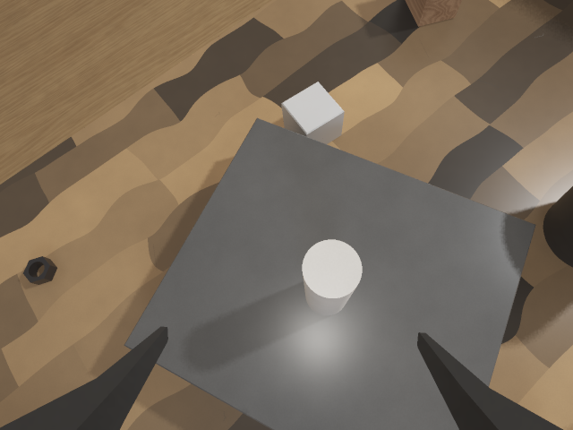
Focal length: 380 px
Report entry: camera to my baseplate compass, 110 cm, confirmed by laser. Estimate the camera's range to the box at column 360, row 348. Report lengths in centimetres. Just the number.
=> 23.6
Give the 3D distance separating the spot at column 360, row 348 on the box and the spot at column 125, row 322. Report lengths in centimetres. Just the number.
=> 18.2
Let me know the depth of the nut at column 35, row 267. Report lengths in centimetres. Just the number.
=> 31.3
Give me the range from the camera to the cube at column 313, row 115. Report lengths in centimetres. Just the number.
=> 30.8
